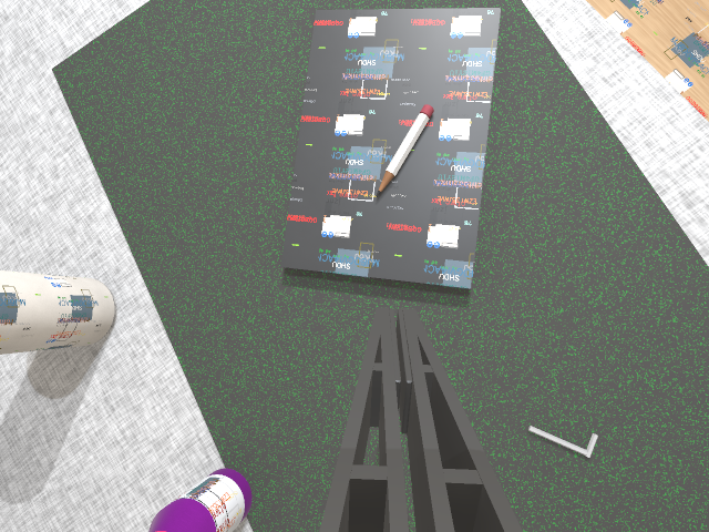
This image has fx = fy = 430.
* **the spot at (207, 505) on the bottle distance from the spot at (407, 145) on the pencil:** 320 mm.
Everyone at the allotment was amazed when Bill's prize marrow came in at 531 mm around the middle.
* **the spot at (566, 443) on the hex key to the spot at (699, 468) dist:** 92 mm.
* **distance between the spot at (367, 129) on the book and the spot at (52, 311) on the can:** 301 mm.
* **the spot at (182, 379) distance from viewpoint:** 405 mm.
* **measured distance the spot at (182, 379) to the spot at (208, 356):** 35 mm.
